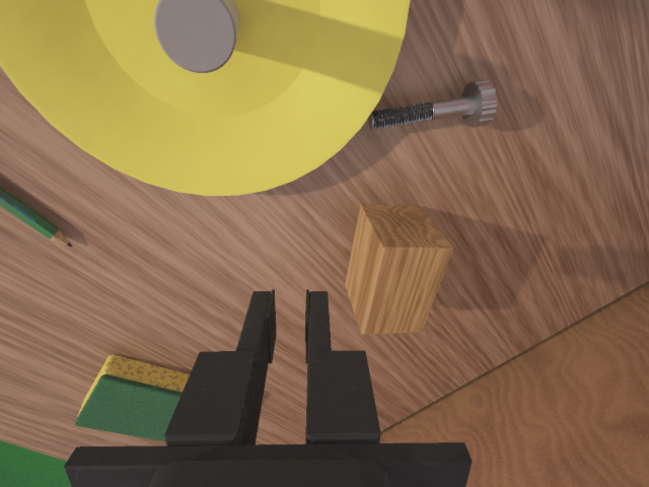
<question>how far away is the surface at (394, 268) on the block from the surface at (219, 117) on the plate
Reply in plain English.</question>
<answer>It comes to 14.9 cm.</answer>
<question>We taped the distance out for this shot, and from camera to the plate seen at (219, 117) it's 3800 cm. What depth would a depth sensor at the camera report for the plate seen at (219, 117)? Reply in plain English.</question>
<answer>That 3800 cm doesn't fit this picture. I'd estimate 23.6 cm.</answer>
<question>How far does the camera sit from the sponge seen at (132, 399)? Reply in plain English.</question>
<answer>That's 33.2 cm.</answer>
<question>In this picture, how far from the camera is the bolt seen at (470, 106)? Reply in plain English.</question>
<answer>Looks like 24.3 cm.</answer>
